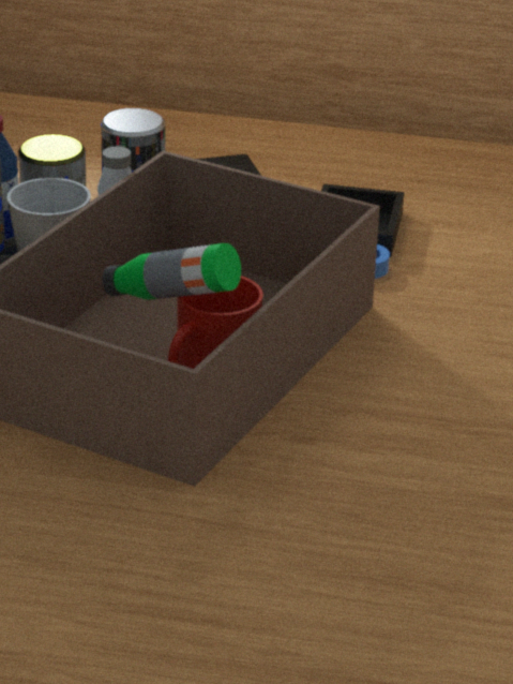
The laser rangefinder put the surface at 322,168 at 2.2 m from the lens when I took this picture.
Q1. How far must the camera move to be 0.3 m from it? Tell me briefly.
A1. That comes to 1.9 m.

